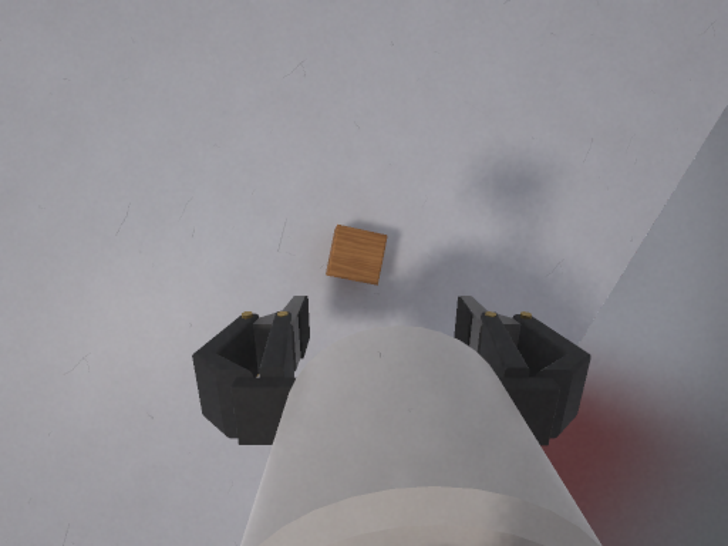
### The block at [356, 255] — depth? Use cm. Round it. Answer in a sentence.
It's 21 centimetres away.

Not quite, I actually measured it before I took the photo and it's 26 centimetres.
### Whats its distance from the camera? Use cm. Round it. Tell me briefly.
26 centimetres.

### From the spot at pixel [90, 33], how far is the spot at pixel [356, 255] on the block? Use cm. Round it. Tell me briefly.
Straight line: 27 centimetres.

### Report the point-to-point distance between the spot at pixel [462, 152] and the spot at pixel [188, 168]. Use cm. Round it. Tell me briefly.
Straight line: 24 centimetres.

